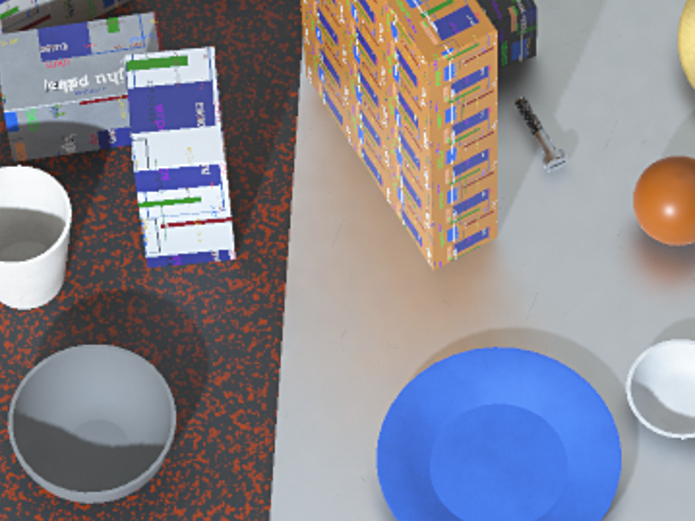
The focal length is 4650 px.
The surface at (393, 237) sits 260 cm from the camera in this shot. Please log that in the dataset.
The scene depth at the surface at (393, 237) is 260 cm.
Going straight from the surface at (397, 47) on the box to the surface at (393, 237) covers 20 cm.
